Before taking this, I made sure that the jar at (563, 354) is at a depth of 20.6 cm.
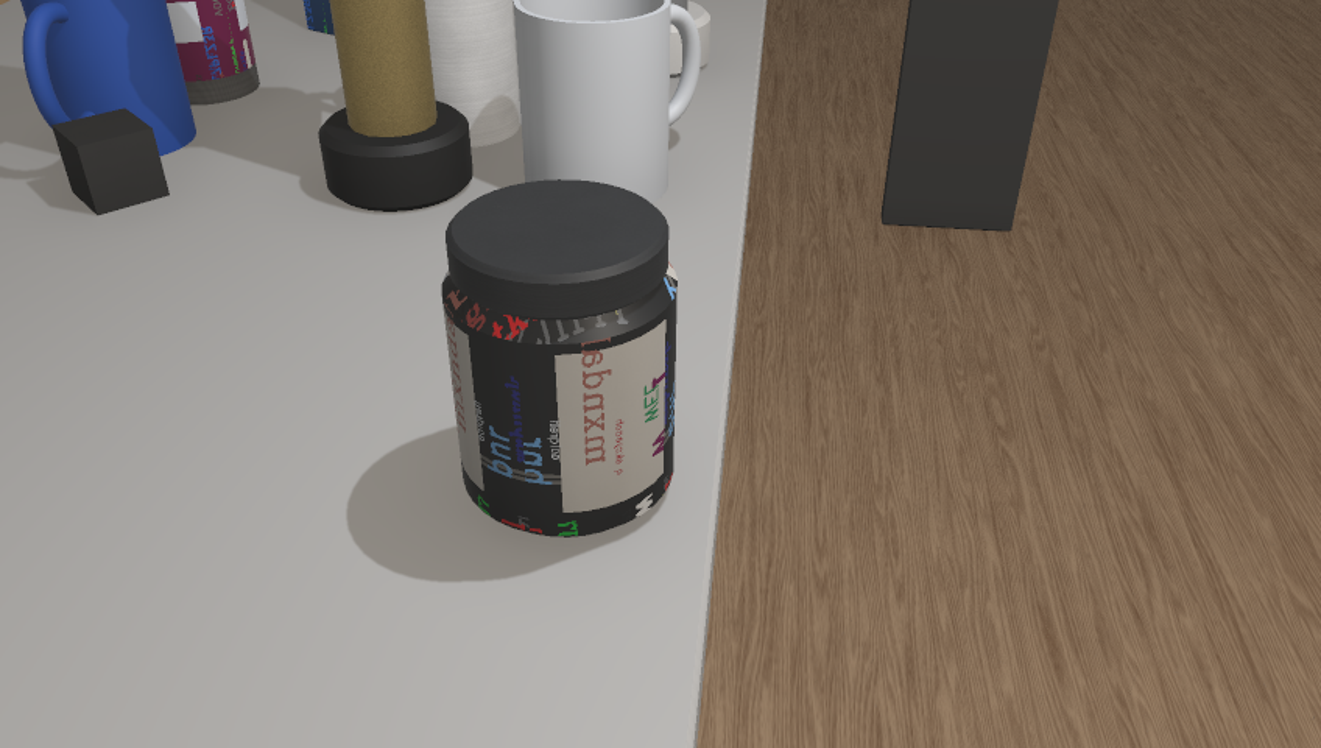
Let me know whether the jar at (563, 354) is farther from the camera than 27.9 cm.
no
